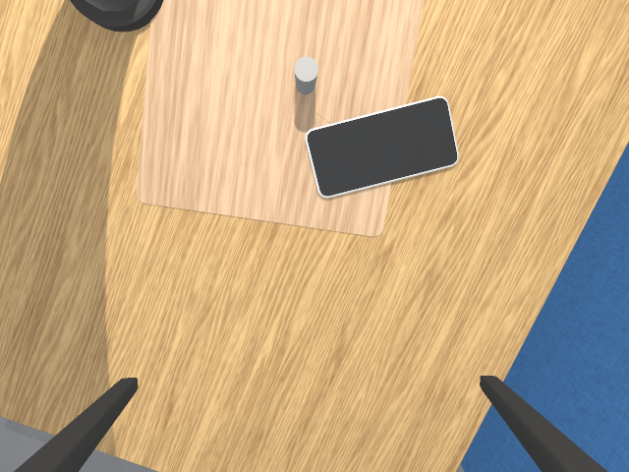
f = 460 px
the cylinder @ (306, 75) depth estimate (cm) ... 37
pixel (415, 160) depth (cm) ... 46
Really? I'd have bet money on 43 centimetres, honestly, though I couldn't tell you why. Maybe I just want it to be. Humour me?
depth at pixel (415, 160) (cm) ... 46
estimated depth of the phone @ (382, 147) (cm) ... 46
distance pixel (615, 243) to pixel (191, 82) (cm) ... 65
